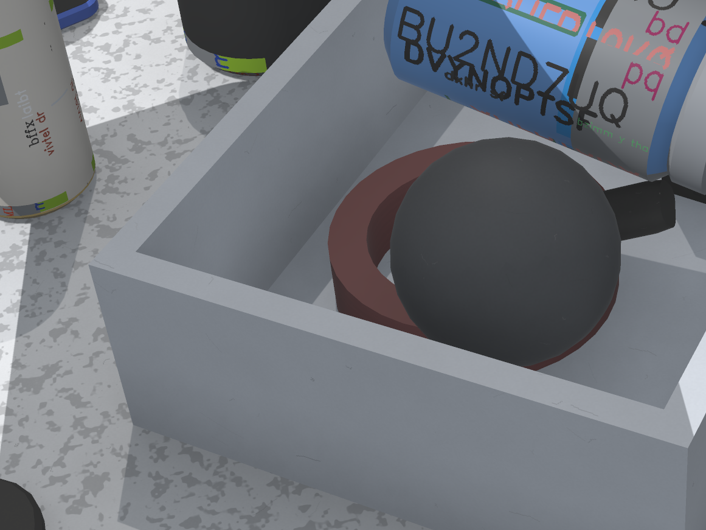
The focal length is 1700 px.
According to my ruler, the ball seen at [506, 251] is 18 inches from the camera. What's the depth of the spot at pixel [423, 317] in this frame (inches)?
18.8 inches.
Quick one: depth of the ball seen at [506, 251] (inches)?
18 inches.
